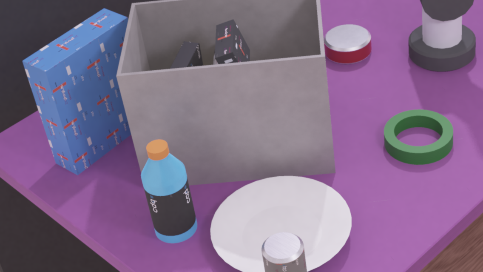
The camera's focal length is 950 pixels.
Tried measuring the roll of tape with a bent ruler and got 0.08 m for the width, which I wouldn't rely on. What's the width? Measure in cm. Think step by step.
Distance from the camera ≈ 147.4 cm
Edge pixels: (384, 137), (453, 137)
Size in pixels = 453 - 384 = 69 px
Real size = distance from the camera · size in pixels / focal length = 147.4 · 69 / 950 = 10.7 cm
